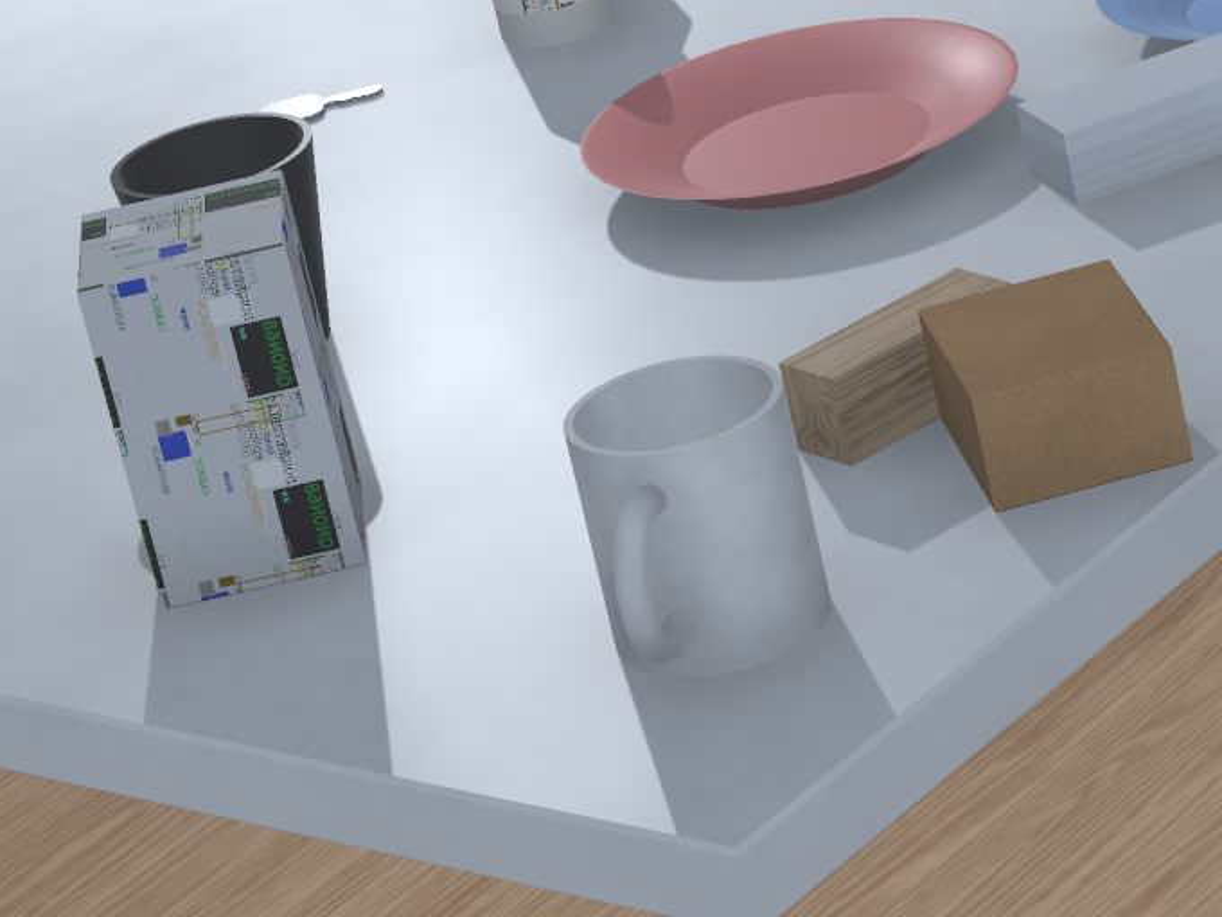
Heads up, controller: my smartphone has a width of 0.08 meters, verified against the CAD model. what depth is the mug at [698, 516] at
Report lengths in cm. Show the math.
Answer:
Real size ≈ 6.8 cm
Endpoints: (591, 542), (805, 491)
Size in pixels = √((805 − 591)² + (542 − 491)²) = 220 px
Focal length ≈ 5480 px
Depth = focal length × real size ÷ size in pixels = 5480 × 6.8 ÷ 220 = 169.4 cm
